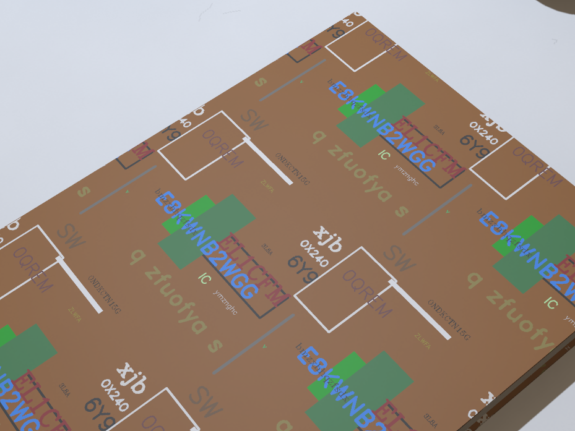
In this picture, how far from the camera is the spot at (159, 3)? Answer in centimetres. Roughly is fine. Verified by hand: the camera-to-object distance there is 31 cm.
31 cm
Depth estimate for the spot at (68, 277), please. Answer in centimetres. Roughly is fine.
24 cm
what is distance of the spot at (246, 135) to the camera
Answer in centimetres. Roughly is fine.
26 cm
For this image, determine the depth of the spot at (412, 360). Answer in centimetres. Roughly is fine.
22 cm
